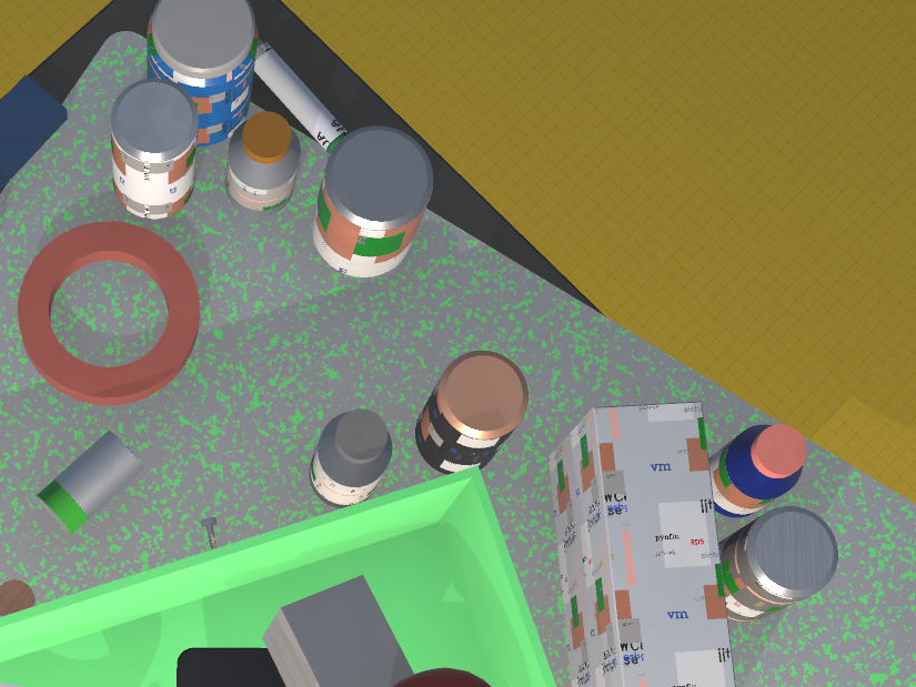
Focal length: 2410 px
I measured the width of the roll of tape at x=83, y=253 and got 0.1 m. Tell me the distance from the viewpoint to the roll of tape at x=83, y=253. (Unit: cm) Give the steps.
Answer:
Actual span ≈ 10.0 cm (from the question)
Edge pixels: (18, 312), (199, 312)
Span in the image = 199 - 18 = 181 px
Depth = focal length × actual span / span in the image = 2410 × 10.0 / 181 = 133.1 cm
